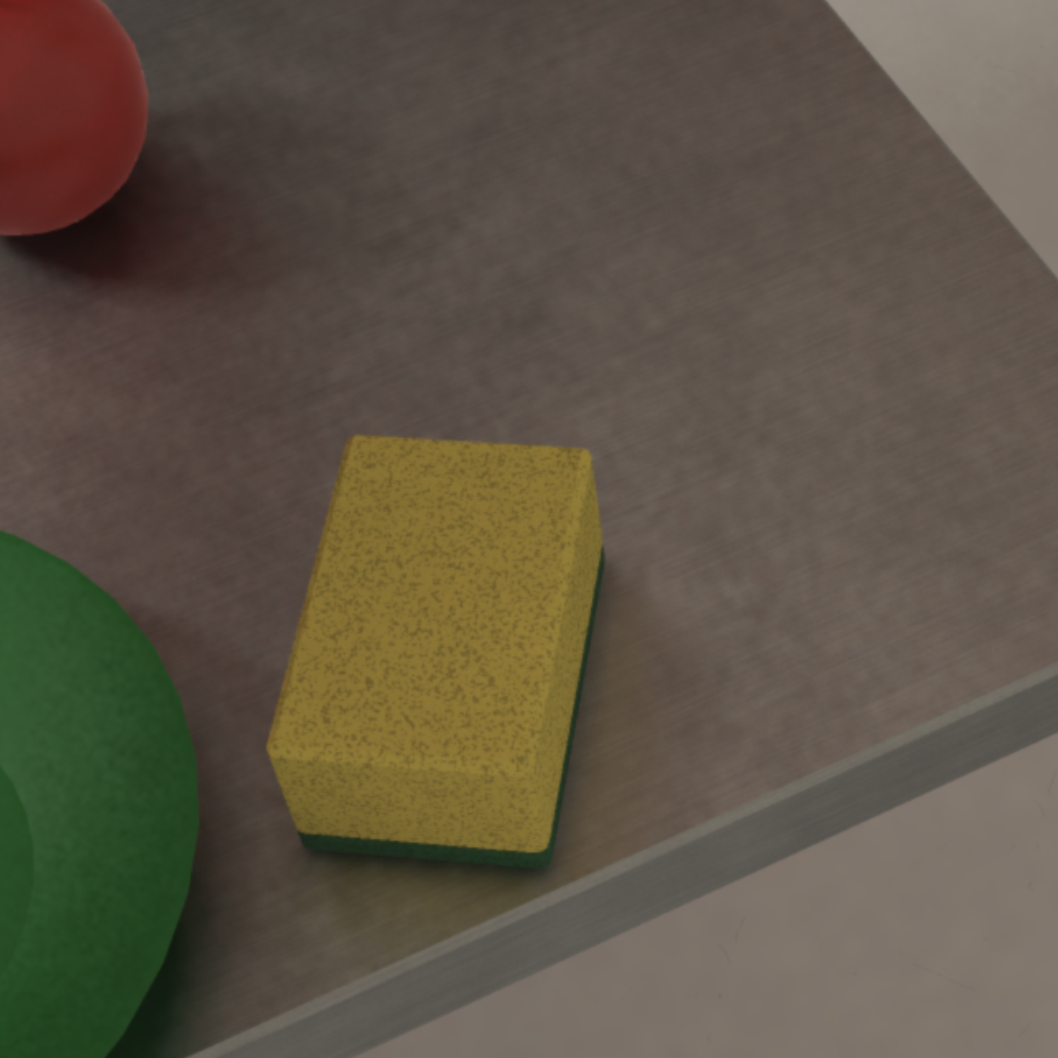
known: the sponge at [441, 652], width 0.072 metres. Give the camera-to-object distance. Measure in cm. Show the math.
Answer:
Physical span = 7.2 cm (your figure)
Opposite edges: (300, 622), (584, 672)
Span in the image = sqrt((584 - 300)^2 + (672 - 622)^2) = 288 px
Focal length ≈ 2320 px
Distance = focal length * physical span / span in the image = 2320 * 7.2 / 288 = 58.0 cm
